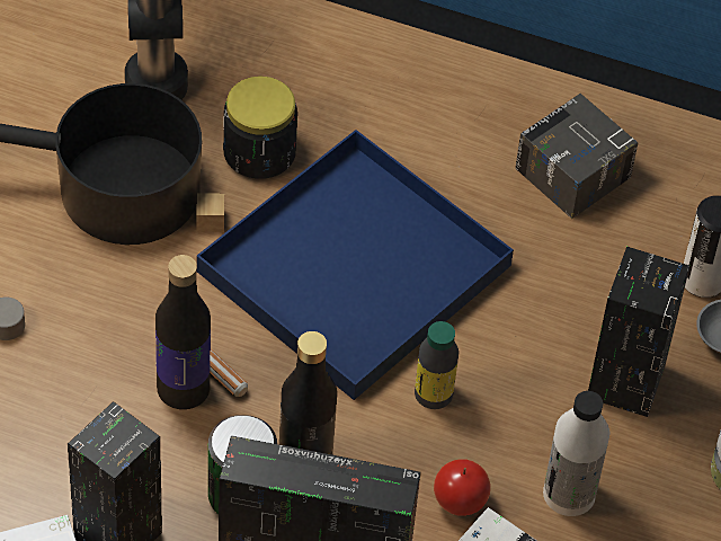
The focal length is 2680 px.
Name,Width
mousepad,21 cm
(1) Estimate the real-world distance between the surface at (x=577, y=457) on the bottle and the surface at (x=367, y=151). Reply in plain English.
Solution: As the crow flies, the surface at (x=577, y=457) on the bottle to the surface at (x=367, y=151) is 55 cm.
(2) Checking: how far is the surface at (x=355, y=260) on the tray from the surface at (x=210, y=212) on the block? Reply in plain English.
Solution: The vector from the surface at (x=355, y=260) on the tray to the surface at (x=210, y=212) on the block has a length of 18 cm.
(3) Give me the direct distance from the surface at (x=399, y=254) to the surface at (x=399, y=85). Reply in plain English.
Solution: Measured in 3D, the distance from the surface at (x=399, y=254) to the surface at (x=399, y=85) is 26 cm.
